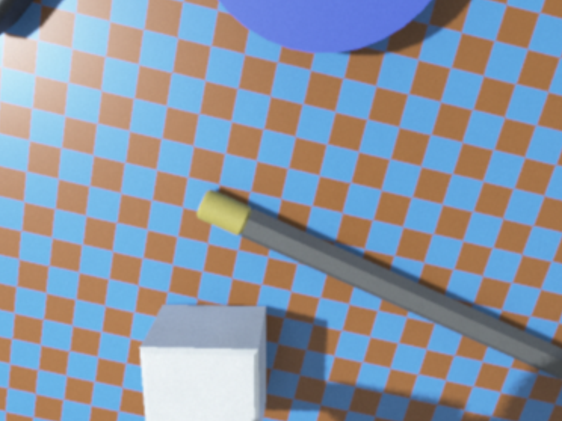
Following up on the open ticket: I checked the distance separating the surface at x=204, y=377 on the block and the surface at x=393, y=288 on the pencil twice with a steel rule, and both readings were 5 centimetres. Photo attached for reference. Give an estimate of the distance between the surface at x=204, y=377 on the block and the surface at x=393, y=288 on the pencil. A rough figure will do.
5 centimetres

